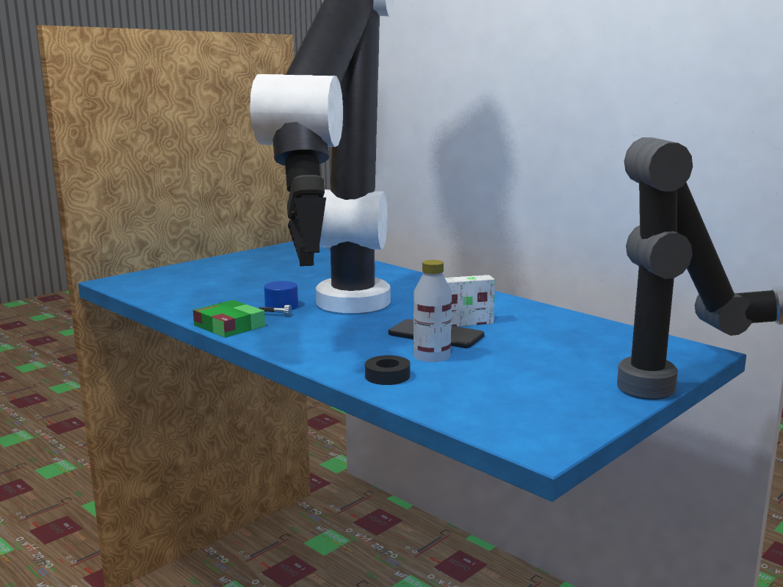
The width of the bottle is 53 mm.
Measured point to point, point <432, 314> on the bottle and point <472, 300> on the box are 179 mm apart.
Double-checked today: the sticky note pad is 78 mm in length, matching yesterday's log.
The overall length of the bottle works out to 146 mm.
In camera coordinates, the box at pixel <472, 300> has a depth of 1321 mm.
